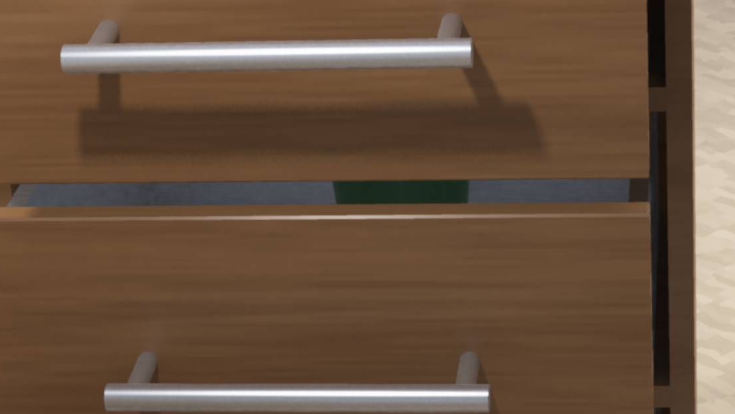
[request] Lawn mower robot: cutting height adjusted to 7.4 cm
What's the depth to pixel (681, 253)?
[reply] 102.3 cm
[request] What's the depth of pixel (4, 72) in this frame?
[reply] 92.2 cm
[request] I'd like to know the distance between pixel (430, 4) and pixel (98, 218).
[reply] 16.1 cm
